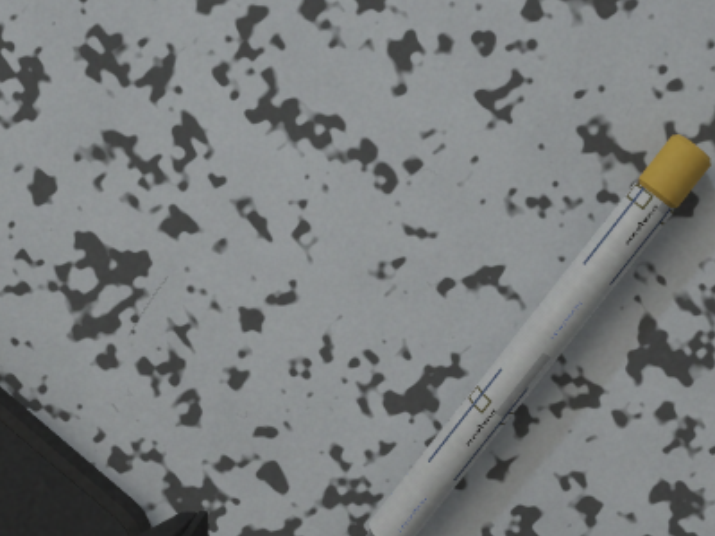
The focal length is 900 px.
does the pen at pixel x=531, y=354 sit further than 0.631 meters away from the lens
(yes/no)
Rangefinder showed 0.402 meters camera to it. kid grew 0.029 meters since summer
no
